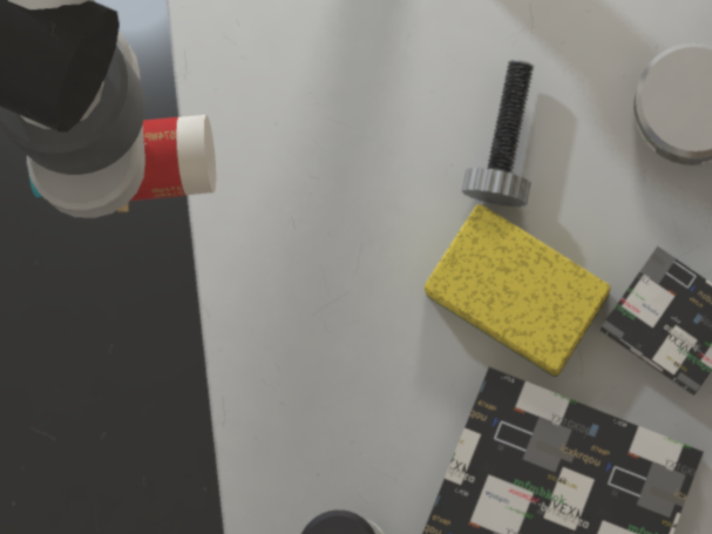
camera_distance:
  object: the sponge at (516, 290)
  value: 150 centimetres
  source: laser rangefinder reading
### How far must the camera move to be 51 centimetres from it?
99 centimetres

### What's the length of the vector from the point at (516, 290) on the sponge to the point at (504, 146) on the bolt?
10 centimetres

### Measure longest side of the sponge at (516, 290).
11 centimetres

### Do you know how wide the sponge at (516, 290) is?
8 centimetres

